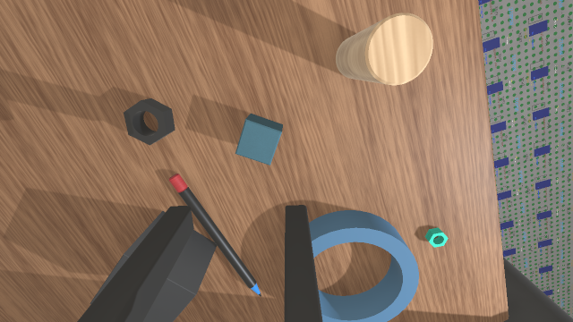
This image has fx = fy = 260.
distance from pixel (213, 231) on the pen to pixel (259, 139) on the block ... 9 cm
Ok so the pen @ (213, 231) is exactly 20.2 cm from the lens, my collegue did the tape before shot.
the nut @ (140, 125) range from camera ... 17.6 cm
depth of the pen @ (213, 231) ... 20.2 cm
